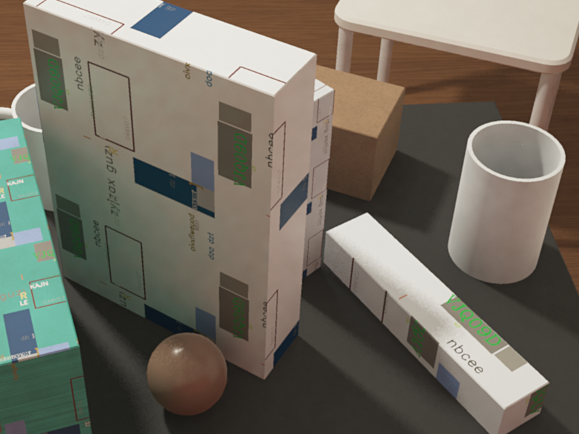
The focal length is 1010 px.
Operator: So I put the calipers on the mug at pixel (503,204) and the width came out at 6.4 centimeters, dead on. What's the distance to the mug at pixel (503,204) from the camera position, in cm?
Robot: 69.8
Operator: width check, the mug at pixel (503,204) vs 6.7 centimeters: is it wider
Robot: no
